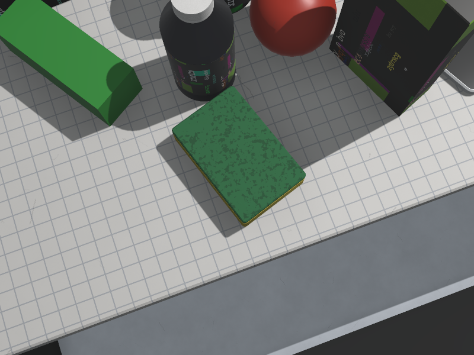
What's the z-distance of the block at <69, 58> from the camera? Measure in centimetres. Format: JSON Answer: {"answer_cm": 49.9}
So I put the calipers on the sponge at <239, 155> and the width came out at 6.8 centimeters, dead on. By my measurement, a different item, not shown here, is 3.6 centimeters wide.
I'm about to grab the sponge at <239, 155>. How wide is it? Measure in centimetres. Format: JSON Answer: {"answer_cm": 6.8}
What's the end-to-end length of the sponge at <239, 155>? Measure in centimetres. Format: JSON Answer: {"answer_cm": 10.4}
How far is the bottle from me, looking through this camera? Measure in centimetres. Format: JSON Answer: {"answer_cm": 43.7}
